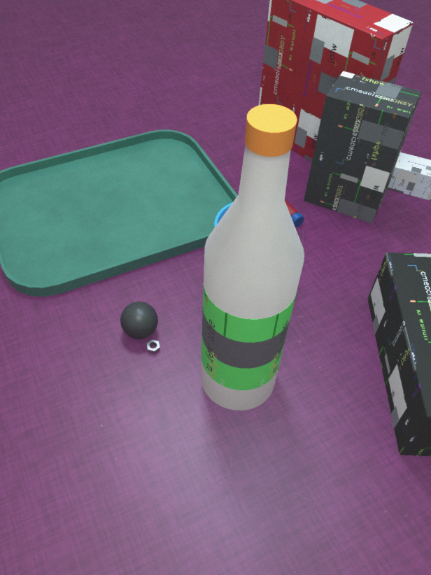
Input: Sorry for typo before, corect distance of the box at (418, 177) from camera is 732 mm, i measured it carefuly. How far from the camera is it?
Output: The depth is 732 mm.
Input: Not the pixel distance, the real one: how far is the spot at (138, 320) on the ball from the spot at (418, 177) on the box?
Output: 423 mm
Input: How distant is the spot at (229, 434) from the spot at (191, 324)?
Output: It comes to 135 mm.
